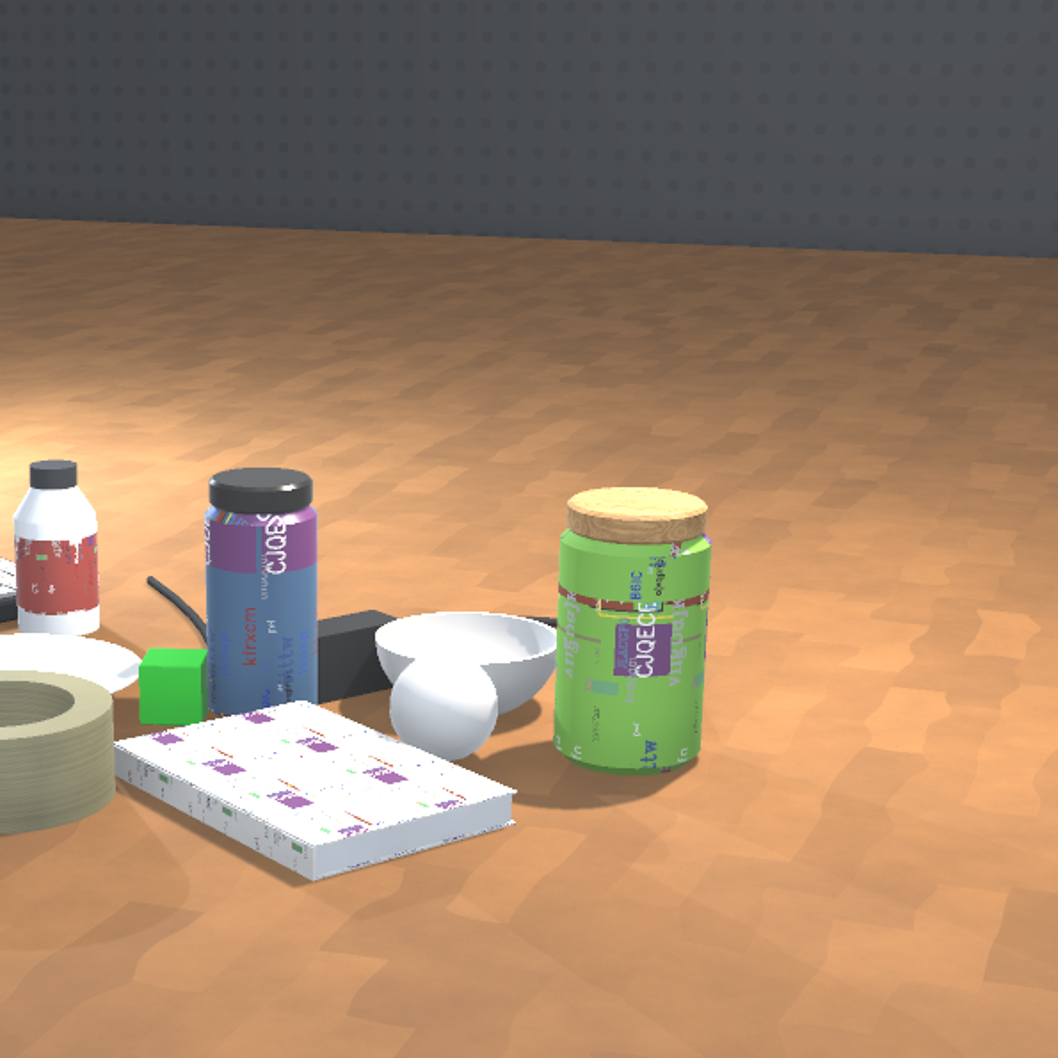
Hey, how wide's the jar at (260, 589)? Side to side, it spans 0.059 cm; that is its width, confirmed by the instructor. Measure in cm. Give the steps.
0.059 cm can't be right, so I'll go by the picture.
Distance from the camera ≈ 116.9 cm
Opposite edges: (207, 593), (316, 592)
Size in the image = √((316 − 207)² + (593 − 592)²) = 109 px
Focal length ≈ 2160 px
Actual size = distance from the camera × size in the image / focal length = 116.9 × 109 / 2160 = 5.9 cm
